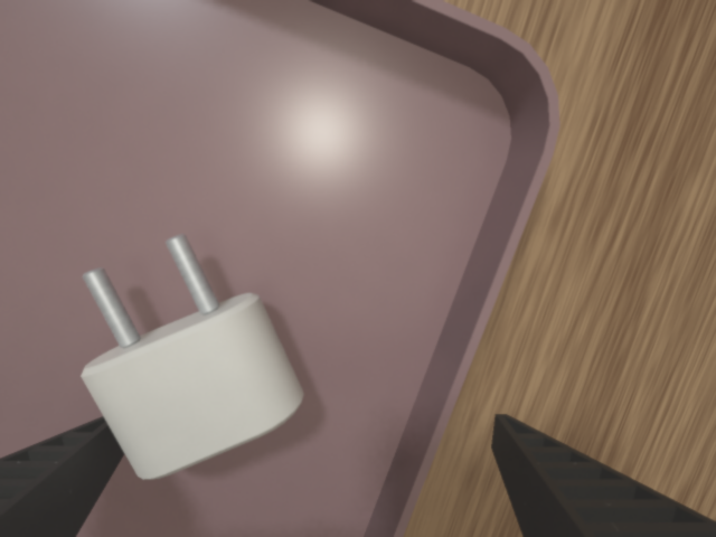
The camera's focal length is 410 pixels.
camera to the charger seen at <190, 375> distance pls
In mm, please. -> 84mm.
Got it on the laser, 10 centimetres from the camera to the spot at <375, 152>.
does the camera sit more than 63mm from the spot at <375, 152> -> Yes.
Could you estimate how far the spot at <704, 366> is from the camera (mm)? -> 121mm.
